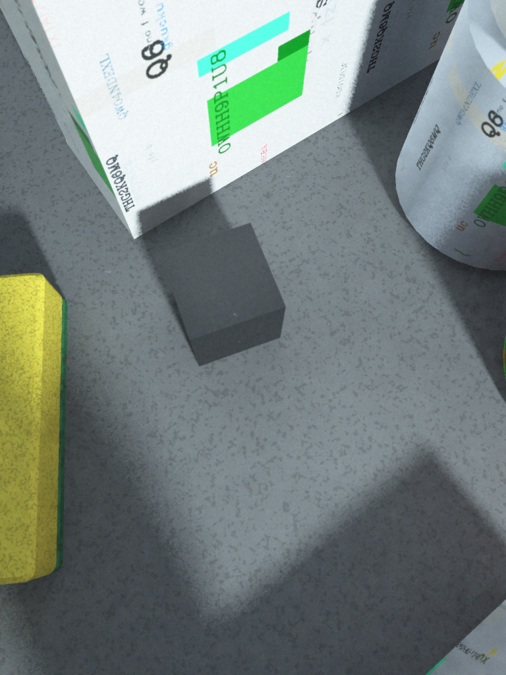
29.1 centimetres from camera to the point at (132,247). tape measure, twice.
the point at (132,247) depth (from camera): 29.1 centimetres
